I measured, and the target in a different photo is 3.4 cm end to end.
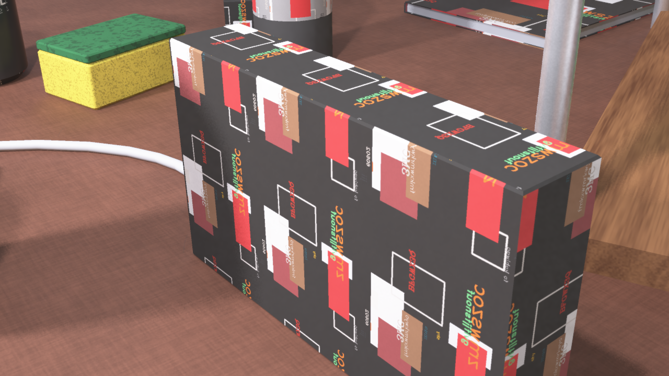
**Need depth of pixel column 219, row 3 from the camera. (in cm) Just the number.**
77.5

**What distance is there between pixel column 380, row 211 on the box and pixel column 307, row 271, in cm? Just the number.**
5.7

